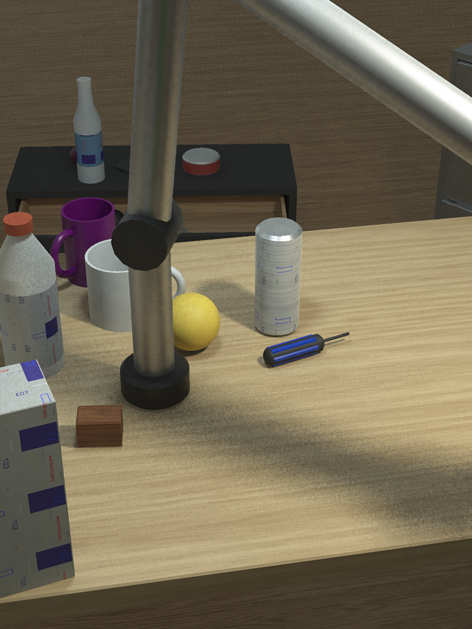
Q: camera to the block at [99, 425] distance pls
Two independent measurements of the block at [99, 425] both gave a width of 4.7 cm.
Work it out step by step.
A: Real span = 4.7 cm (your figure)
Opposite edges: (75, 426), (123, 425)
Span in the image = √((123 − 75)² + (426 − 425)²) = 48 px
Focal length ≈ 1090 px
Depth = focal length × real span / span in the image = 1090 × 4.7 / 48 = 106.7 cm
